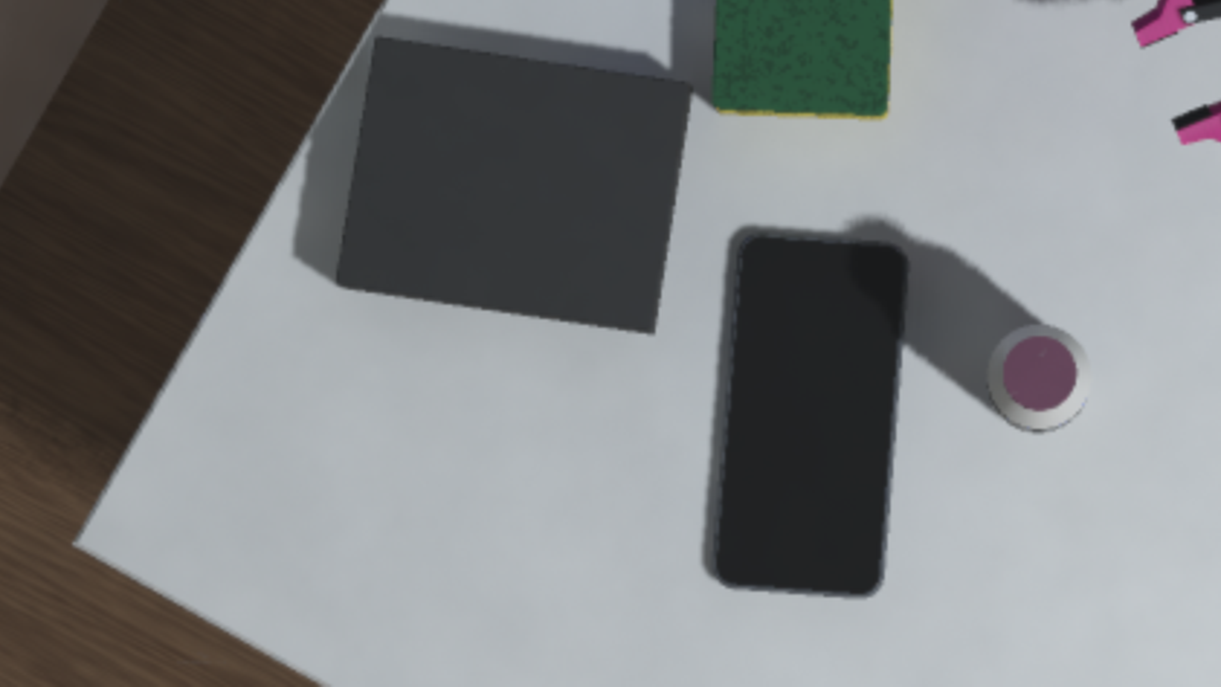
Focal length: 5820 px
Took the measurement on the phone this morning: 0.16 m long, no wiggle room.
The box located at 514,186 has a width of 0.15 m.
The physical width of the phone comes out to 0.08 m.
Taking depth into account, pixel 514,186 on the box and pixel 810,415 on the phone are 0.17 m apart.
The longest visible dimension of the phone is 0.16 m.
